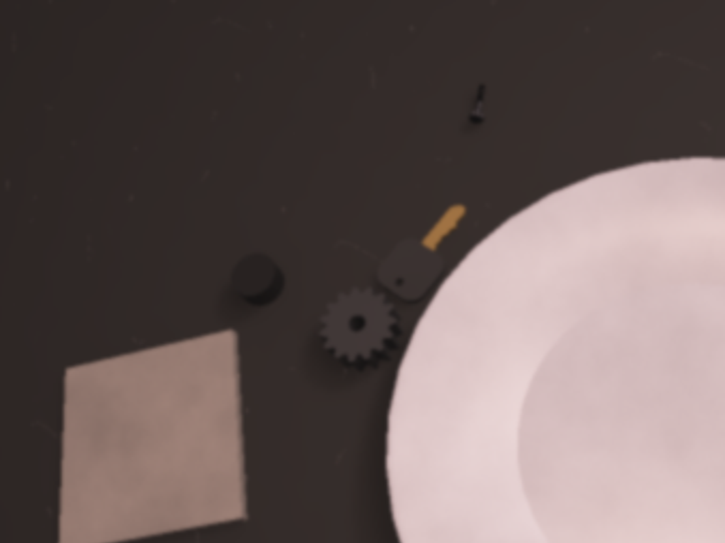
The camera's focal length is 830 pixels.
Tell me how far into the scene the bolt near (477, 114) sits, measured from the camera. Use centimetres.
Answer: 38.9 centimetres
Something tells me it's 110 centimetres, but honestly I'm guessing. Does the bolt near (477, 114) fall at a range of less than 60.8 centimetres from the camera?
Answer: Yes
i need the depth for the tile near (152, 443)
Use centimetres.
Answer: 36.8 centimetres
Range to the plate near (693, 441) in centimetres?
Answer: 30.1 centimetres
